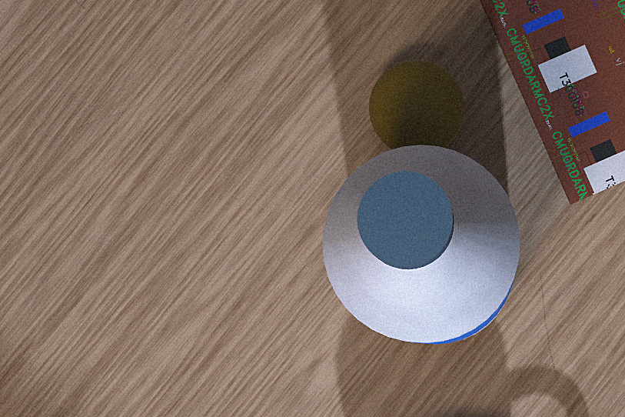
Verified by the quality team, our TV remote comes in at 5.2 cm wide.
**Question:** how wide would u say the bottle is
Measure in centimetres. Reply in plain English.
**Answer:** Edge to edge, the bottle spans 7.4 cm.

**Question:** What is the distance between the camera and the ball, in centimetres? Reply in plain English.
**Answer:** The distance between the lens and the ball is 76.4 cm.

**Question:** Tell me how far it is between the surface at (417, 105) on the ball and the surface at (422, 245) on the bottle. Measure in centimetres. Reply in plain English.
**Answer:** Measured in 3D, the distance from the surface at (417, 105) on the ball to the surface at (422, 245) on the bottle is 26.8 cm.

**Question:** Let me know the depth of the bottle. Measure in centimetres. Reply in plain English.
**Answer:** The camera sees the bottle at a depth of 50.6 cm.

